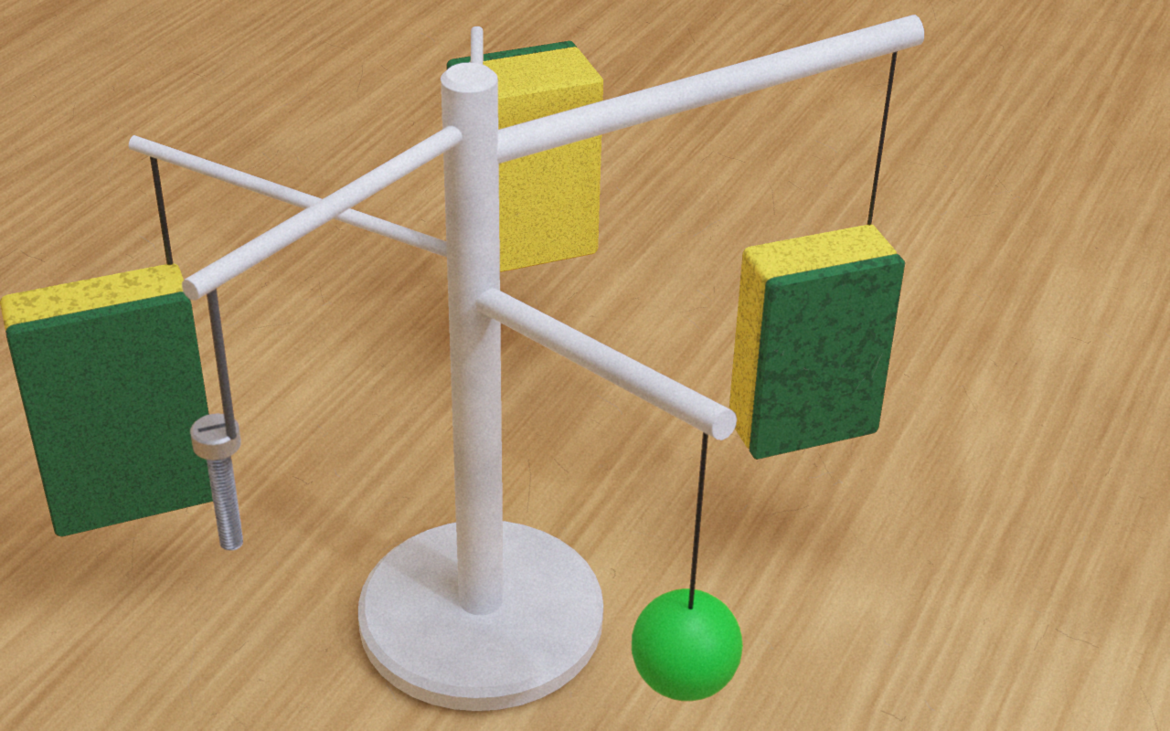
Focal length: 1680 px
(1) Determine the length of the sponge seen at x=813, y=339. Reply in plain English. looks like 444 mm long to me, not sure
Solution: That's around 94 mm.
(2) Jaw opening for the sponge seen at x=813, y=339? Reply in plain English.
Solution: Somewhere near 64 mm.
